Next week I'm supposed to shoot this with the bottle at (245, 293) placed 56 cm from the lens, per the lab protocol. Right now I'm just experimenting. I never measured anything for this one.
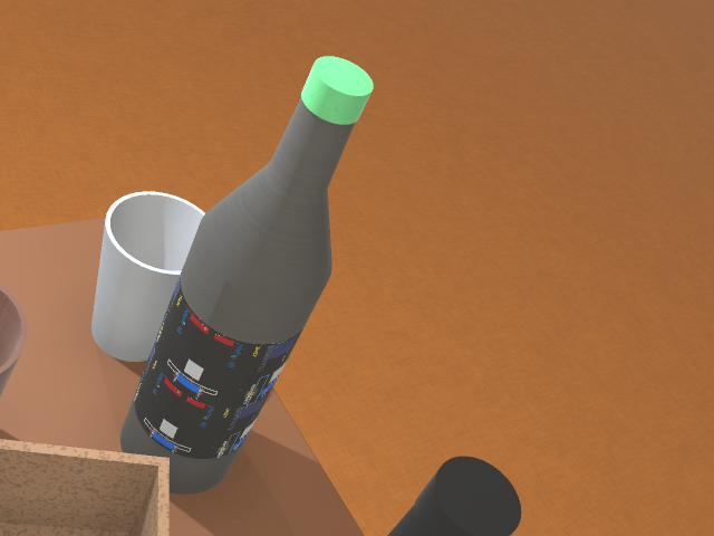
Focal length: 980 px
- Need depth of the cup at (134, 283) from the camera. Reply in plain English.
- The camera is separated from the cup at (134, 283) by 62 cm.
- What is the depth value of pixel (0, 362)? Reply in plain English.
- Seen from the camera, pixel (0, 362) lies at a depth of 56 cm.
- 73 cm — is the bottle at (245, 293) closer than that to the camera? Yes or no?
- Yes.
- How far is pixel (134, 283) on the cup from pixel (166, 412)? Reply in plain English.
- The segment joining pixel (134, 283) on the cup and pixel (166, 412) has a length of 9 cm.
